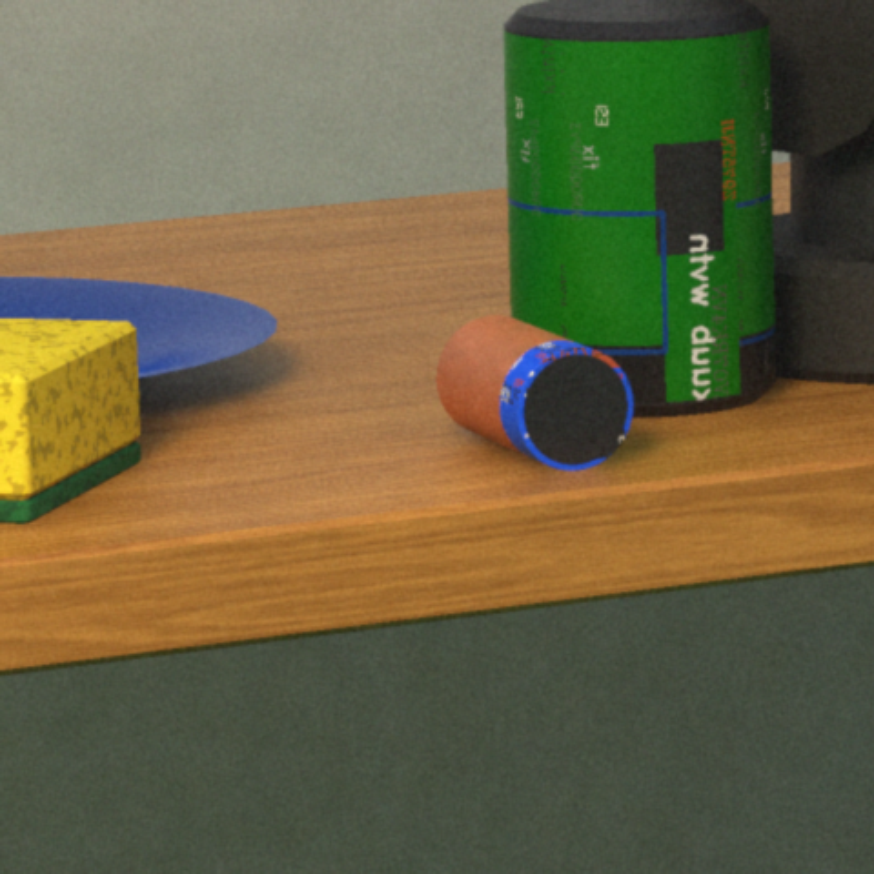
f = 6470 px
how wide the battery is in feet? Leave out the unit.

0.1

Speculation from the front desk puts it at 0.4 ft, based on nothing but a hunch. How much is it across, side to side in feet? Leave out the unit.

0.1

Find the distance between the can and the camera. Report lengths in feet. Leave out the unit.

5.8

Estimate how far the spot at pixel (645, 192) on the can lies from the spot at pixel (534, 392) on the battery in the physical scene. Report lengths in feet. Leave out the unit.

0.3

